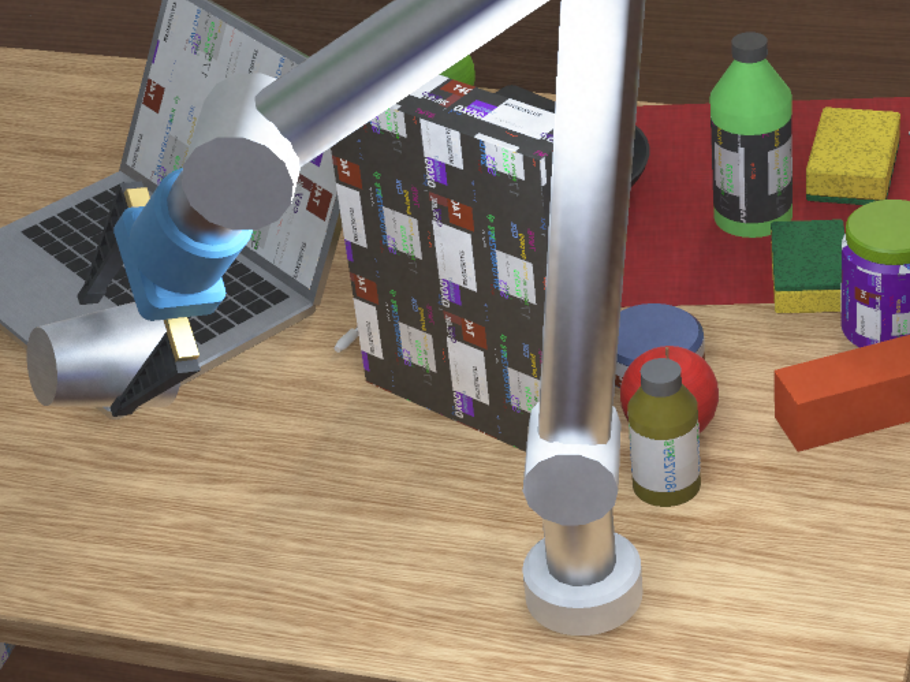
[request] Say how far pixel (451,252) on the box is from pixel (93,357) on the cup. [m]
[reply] 0.31 m.
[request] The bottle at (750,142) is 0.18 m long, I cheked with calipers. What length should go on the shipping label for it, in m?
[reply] 0.18 m.
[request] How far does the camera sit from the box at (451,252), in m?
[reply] 1.67 m.
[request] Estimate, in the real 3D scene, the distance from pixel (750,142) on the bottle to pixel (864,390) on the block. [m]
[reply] 0.28 m.
